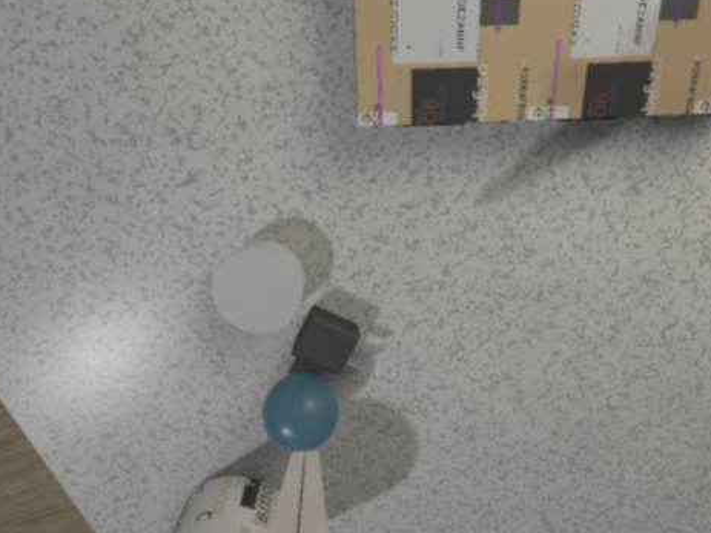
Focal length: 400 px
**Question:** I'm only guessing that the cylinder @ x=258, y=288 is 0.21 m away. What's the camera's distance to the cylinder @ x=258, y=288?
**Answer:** 0.2 m

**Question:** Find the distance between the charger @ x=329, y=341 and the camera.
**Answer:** 0.213 m

